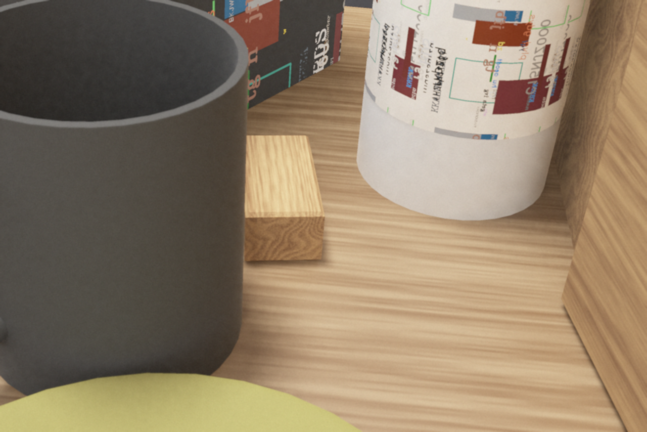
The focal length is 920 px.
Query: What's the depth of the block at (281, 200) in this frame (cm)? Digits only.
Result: 35.4
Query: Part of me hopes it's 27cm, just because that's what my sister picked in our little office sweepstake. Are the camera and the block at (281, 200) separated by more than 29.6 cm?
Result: Yep
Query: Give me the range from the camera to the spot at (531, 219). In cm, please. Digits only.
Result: 39.8
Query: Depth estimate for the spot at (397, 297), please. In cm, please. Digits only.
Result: 34.8
